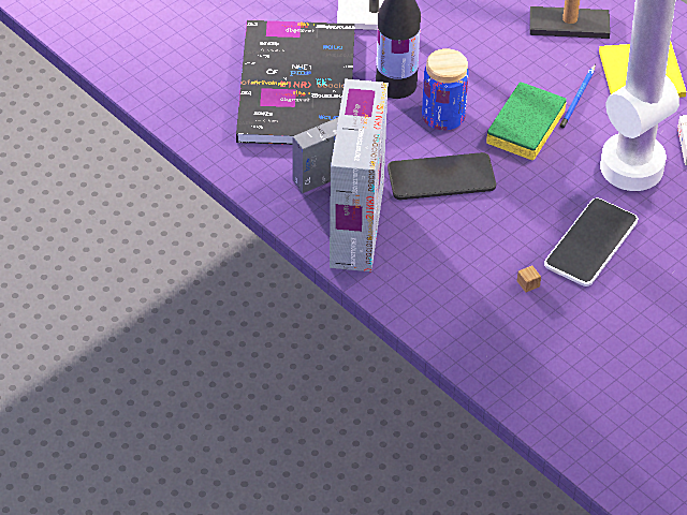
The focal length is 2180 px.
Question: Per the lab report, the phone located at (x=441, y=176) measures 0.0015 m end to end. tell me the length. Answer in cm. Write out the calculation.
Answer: 0.0015 m can't be right, so I'll go by the picture.
Depth ~ 302.9 cm
Edge pixels: (390, 181), (491, 171)
Apparent size = sqrt((491 - 390)**2 + (181 - 171)**2) = 101 px
Actual size = depth * apparent size / focal length = 302.9 * 101 / 2180 = 14.0 cm
